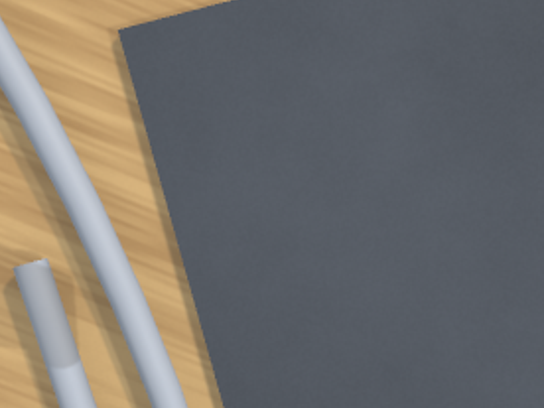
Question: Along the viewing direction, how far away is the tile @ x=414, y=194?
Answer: approximately 14.9 cm

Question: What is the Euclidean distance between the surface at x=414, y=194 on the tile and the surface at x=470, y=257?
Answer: approximately 1.8 cm

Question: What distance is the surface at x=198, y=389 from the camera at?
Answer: approximately 15.7 cm

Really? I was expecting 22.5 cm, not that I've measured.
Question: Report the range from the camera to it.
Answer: approximately 15.7 cm

